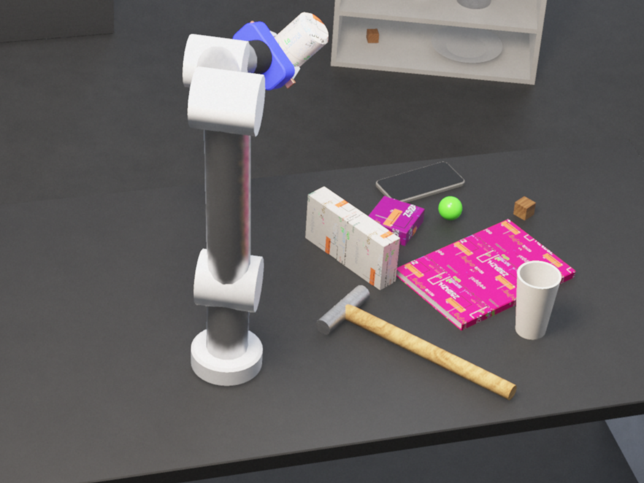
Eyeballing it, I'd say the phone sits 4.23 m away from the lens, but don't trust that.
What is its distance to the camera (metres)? ~3.25 m
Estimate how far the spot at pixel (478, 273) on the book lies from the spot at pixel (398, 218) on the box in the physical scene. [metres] ~0.18 m
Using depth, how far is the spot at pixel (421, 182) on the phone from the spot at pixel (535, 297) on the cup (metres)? ~0.44 m
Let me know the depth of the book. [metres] ~3.05 m
